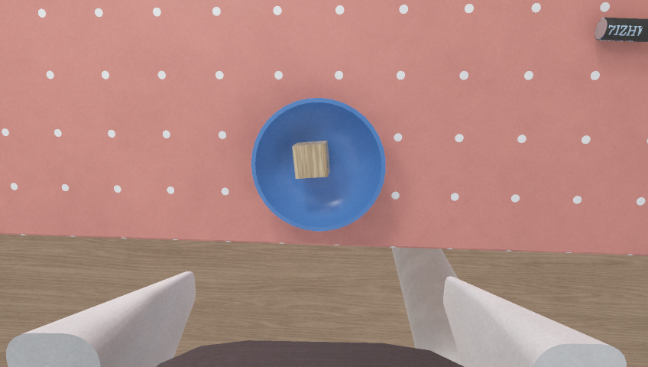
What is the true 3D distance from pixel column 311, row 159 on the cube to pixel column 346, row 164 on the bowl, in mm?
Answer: 34
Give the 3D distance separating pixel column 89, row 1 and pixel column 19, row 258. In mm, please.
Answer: 1186
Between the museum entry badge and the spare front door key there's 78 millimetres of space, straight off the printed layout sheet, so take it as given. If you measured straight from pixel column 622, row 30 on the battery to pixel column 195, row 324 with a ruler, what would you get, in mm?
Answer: 1191
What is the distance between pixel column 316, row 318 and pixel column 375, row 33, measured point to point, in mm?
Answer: 984
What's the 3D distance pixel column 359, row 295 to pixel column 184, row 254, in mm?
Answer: 505
